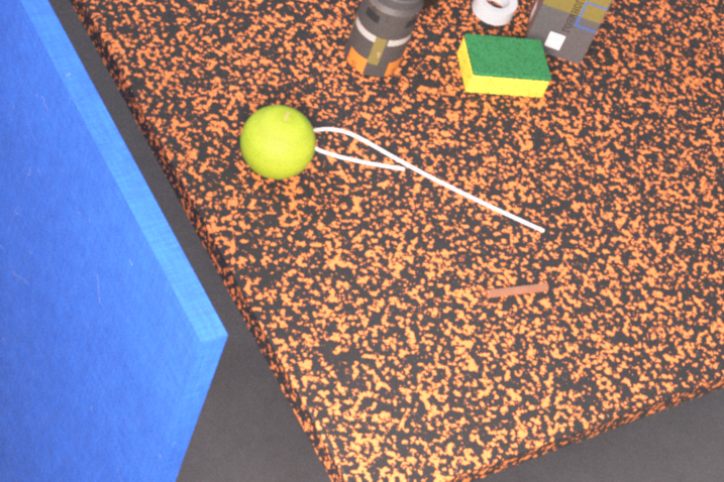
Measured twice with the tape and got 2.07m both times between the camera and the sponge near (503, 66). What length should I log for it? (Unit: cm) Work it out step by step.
Depth ≈ 207.0 cm (from the question)
Edges: (459, 62), (548, 68)
Apparent size = sqrt((548 - 459)^2 + (68 - 62)^2) = 89 px
Focal length ≈ 1790 px
Actual size = depth * apparent size / focal length = 207.0 * 89 / 1790 = 10.3 cm
